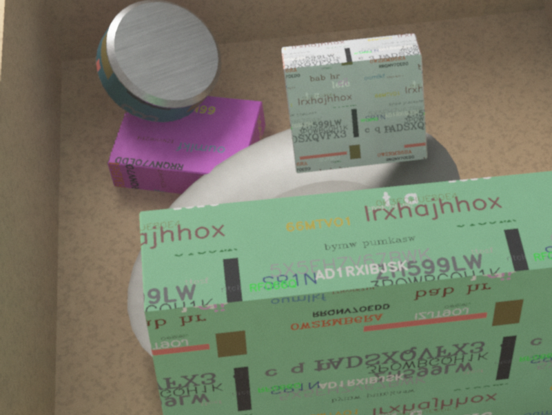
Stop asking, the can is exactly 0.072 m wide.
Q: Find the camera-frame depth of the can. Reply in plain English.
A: The depth is 0.84 m.
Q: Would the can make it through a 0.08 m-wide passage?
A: Yes
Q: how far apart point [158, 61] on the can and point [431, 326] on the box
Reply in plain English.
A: It comes to 0.348 m.
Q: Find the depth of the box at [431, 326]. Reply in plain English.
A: 0.563 m from the camera.
